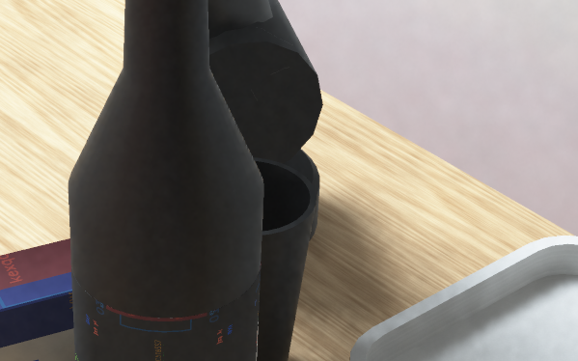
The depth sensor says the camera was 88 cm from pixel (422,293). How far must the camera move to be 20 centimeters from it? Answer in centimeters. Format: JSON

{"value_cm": 68}

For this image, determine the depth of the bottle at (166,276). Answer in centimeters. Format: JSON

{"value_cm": 60.1}

